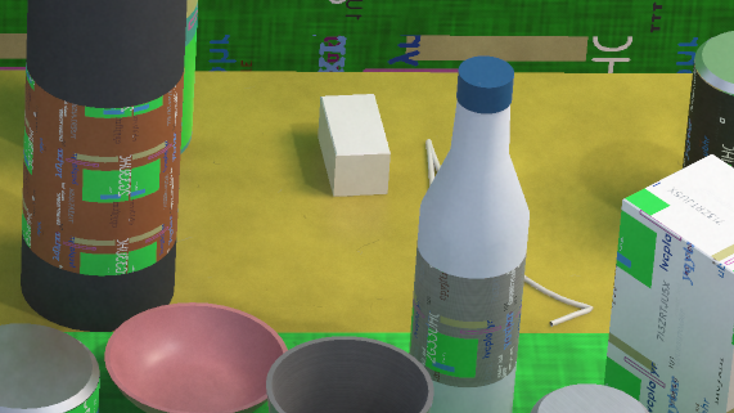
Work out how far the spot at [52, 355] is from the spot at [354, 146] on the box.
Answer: around 0.9 ft
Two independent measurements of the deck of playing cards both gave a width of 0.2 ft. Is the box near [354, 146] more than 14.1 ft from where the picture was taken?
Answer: no
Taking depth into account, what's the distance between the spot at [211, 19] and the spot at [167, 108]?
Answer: around 1.4 ft
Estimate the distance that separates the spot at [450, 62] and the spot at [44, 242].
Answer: around 1.6 ft
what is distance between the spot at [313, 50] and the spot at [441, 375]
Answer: around 1.6 ft
